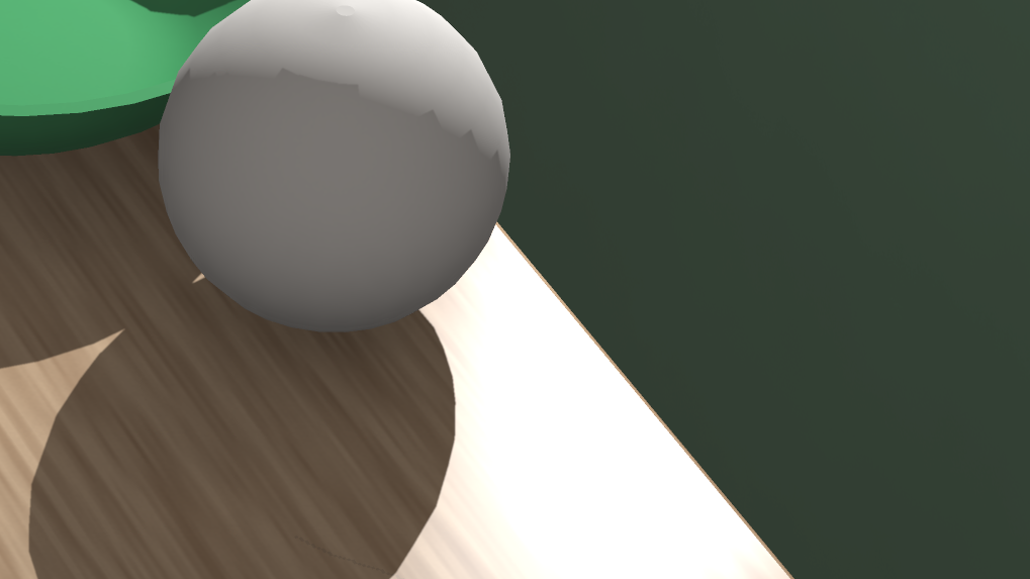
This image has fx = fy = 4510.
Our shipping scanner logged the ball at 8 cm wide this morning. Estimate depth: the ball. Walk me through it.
True span = 8.0 cm (from the question)
Edges: (197, 46), (471, 265)
Span in the image = √((471 - 197)² + (265 - 46)²) = 351 px
Distance from the camera = focal length · true span / span in the image = 4510 · 8.0 / 351 = 102.8 cm
